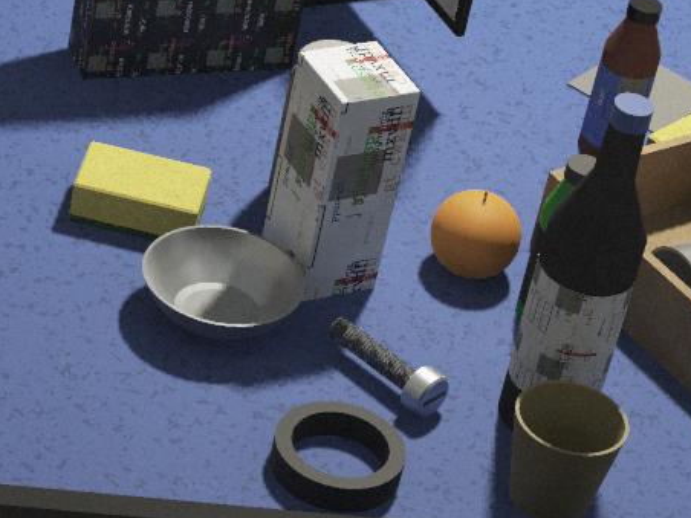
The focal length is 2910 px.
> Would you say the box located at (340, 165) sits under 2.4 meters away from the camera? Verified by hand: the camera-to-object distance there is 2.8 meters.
No
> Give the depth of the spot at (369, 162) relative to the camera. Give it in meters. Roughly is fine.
2.8 meters
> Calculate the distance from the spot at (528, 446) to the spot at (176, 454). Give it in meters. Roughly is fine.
0.3 meters
